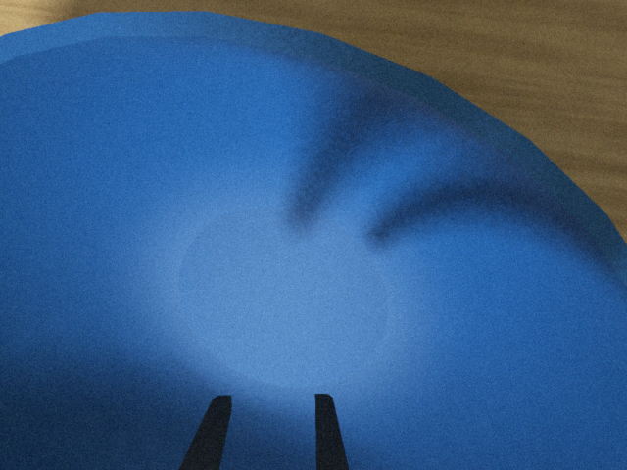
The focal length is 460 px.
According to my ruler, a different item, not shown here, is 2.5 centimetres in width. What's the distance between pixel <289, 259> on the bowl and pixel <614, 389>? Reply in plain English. The distance from pixel <289, 259> on the bowl to pixel <614, 389> is 8.7 centimetres.
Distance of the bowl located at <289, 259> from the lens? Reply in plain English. The range from the camera to the bowl located at <289, 259> is 14.1 centimetres.
